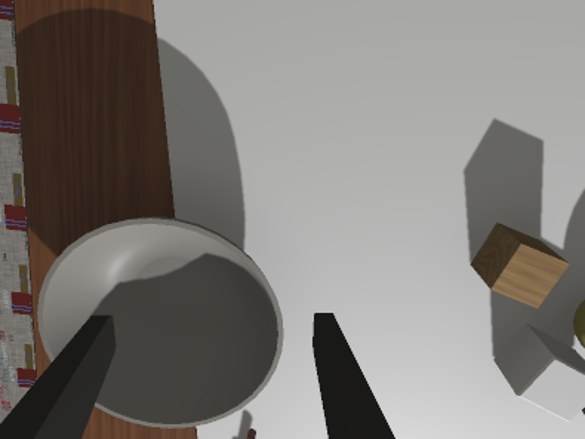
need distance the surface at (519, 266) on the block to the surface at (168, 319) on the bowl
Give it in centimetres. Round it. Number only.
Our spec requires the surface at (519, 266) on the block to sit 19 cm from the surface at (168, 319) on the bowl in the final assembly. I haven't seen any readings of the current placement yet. 21
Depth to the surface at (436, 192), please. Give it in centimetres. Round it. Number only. 28
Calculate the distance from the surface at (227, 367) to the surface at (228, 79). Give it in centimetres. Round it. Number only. 17
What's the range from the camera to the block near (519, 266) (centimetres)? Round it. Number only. 26
